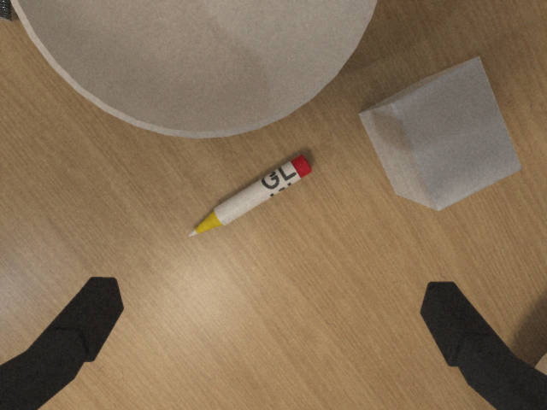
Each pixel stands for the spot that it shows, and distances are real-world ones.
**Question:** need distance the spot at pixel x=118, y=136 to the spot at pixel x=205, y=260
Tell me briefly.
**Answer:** About 9.6 cm apart.

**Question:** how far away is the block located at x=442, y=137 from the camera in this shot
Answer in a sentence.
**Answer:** The depth is 15.1 cm.

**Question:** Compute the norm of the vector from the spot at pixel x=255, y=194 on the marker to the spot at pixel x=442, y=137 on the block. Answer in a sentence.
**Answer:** It's about 10.3 cm.

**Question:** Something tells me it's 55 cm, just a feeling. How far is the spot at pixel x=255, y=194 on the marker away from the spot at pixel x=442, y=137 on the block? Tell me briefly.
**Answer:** Approximately 10.3 cm.

